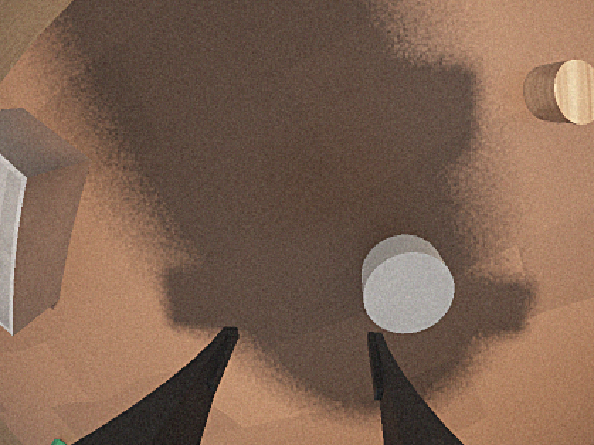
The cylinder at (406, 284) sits 13.8 centimeters from the camera.
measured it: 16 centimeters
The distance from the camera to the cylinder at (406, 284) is 16 centimeters.
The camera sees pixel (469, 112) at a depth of 15.5 centimeters.
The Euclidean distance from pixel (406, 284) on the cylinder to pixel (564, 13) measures 17.4 centimeters.
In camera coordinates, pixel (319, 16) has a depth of 15.1 centimeters.
